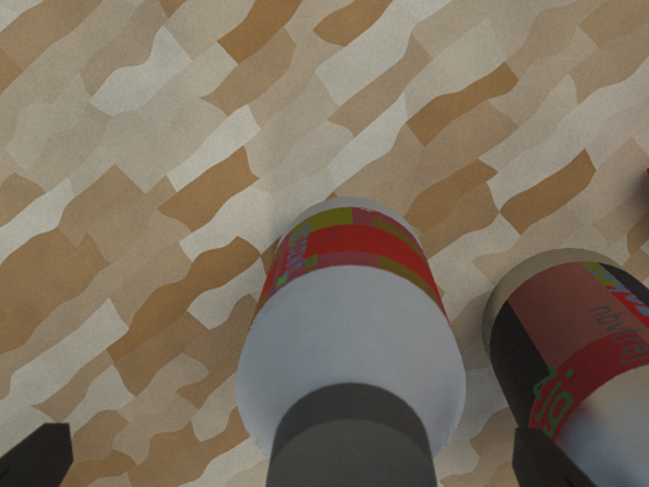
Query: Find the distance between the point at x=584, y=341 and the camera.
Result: About 171 mm
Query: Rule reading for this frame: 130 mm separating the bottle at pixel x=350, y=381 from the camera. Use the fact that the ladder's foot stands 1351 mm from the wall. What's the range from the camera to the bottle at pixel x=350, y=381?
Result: 130 mm
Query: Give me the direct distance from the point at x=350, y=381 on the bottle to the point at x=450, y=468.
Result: About 146 mm
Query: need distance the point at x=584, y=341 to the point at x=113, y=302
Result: About 155 mm
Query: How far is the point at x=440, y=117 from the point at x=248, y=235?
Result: About 73 mm
